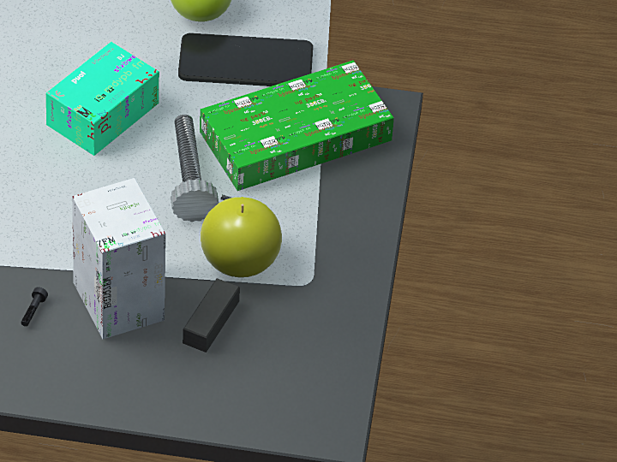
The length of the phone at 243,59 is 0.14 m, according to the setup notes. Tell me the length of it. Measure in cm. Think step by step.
Actual size = 14.0 cm (given)
No estimate is needed, so the answer is 14.0 cm.
